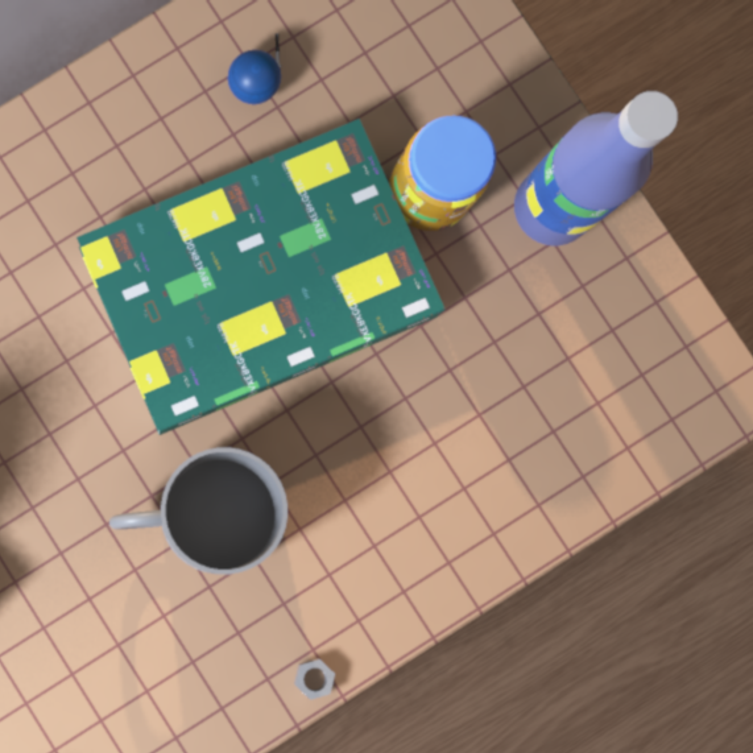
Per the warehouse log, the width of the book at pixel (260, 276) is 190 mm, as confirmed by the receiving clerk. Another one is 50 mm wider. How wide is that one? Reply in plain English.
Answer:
It works out to 240 mm.
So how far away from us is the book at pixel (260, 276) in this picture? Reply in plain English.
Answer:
It's 1372 mm away.
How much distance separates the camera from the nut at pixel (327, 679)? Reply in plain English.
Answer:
The camera is 1365 mm from the nut at pixel (327, 679).
